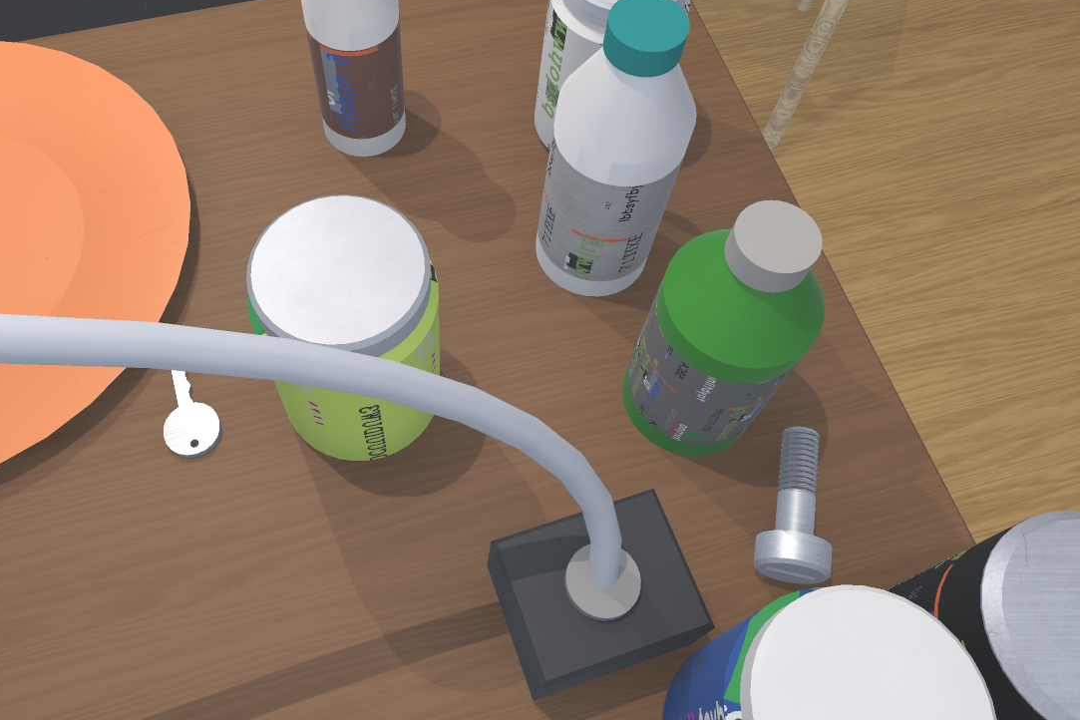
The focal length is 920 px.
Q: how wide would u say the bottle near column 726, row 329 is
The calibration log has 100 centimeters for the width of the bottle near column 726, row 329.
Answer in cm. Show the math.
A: 100 centimeters can't be right, so I'll go by the picture.
Distance ≈ 35.0 cm
Edges: (664, 277), (788, 374)
Apparent size = √((788 - 664)² + (374 - 277)²) = 157 px
Actual size = distance · apparent size / focal length = 35.0 · 157 / 920 = 6.0 cm
